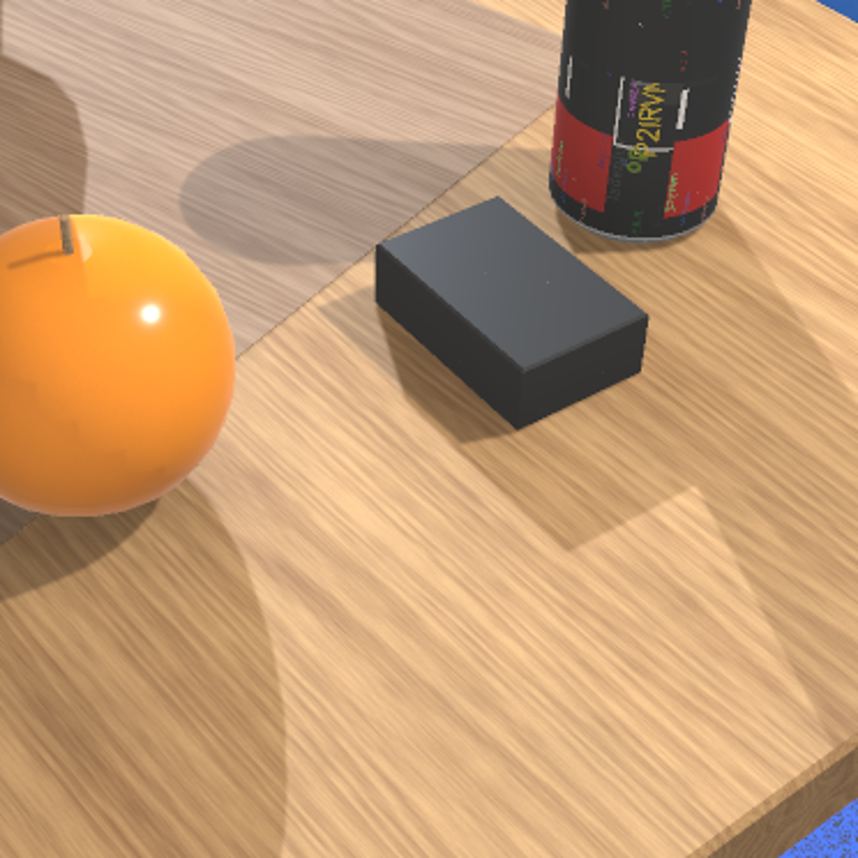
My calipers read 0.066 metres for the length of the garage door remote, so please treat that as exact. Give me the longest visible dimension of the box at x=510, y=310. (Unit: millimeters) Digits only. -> 71
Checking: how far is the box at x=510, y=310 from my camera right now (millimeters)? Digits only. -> 509
